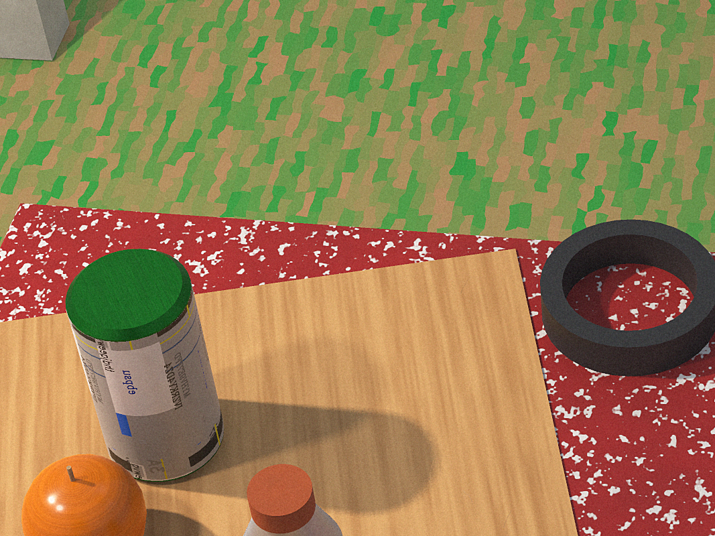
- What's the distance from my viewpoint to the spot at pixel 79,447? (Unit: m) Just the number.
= 1.154
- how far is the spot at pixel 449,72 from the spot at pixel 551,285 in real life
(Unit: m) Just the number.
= 1.628
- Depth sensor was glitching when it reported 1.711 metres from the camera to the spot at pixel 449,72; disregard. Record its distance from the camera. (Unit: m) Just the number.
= 2.778
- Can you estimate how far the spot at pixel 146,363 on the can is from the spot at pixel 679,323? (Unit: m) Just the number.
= 0.299
